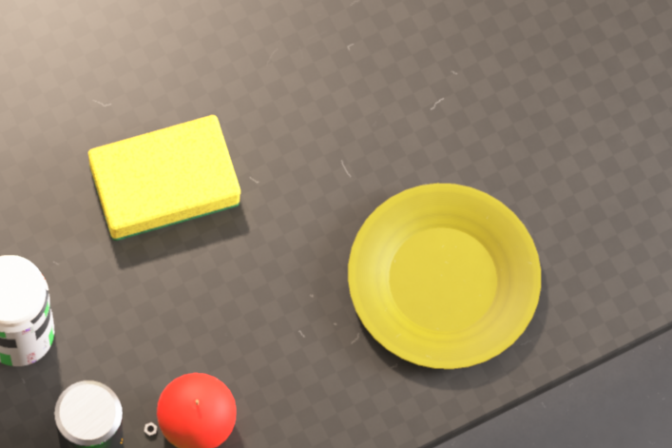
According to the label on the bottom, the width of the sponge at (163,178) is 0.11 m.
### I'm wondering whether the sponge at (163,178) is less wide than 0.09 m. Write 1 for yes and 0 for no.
0

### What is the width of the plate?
0.22 m

